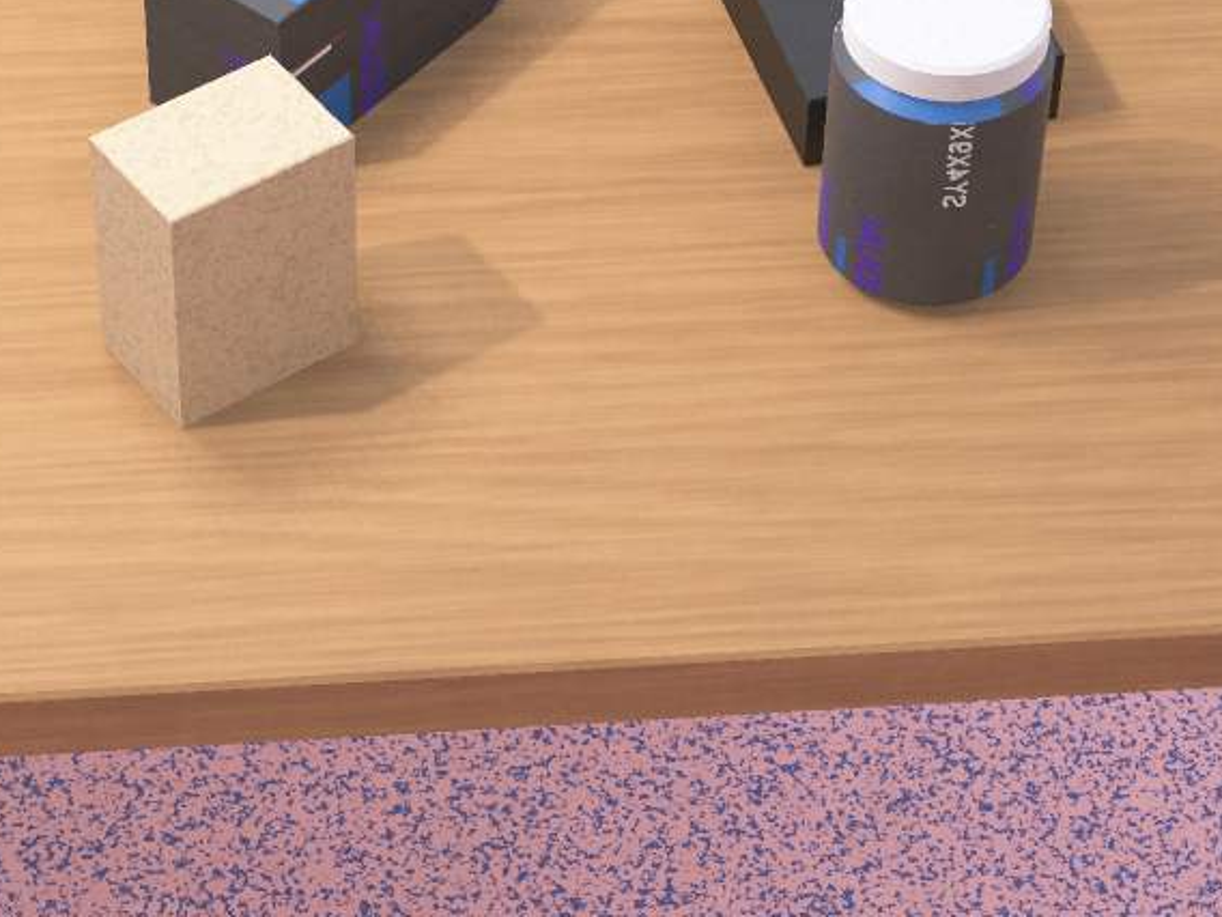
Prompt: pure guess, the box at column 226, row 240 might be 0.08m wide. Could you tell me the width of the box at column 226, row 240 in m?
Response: 0.1

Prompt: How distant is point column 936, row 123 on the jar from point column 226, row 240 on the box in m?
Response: 0.23

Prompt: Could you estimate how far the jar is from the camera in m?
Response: 1.48

